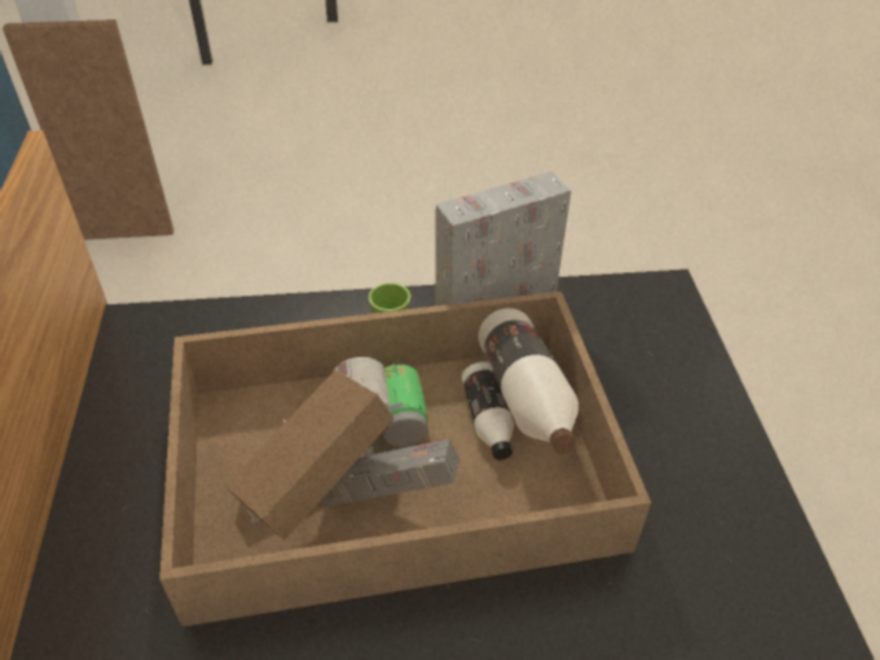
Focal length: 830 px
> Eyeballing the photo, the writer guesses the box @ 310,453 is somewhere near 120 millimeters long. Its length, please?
~209 millimeters
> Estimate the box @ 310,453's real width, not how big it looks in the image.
~102 millimeters
